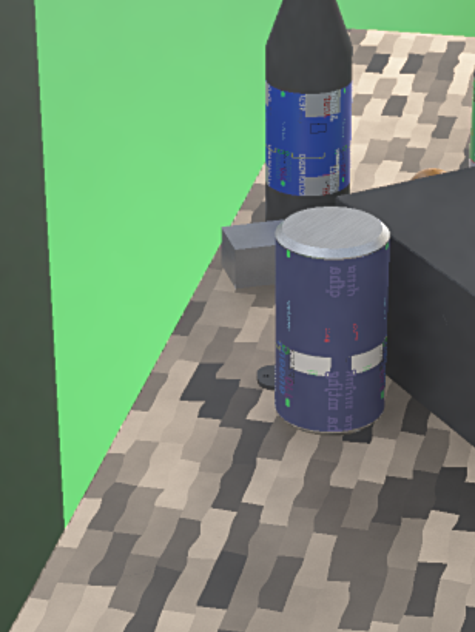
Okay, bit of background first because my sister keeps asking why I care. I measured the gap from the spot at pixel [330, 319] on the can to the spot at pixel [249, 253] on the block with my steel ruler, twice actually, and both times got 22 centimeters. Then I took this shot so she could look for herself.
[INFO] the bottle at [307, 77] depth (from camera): 141.5 centimeters.
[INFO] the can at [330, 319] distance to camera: 119.6 centimeters.
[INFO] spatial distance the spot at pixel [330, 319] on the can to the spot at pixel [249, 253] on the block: 22 centimeters.
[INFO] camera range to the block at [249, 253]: 140.7 centimeters.
